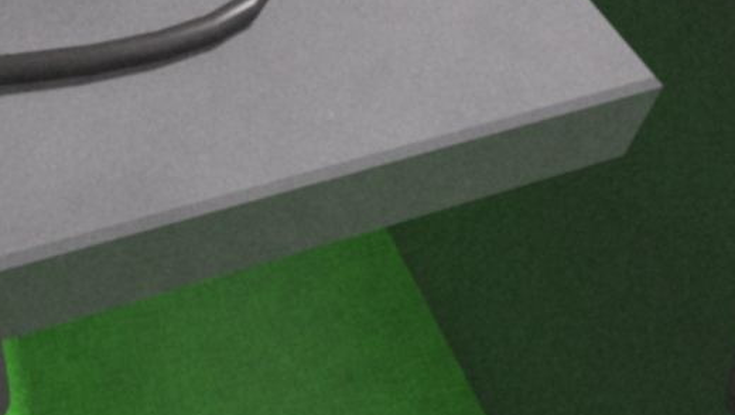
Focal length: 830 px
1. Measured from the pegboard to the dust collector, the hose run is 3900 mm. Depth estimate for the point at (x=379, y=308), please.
~1226 mm
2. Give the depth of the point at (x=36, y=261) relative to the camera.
~157 mm
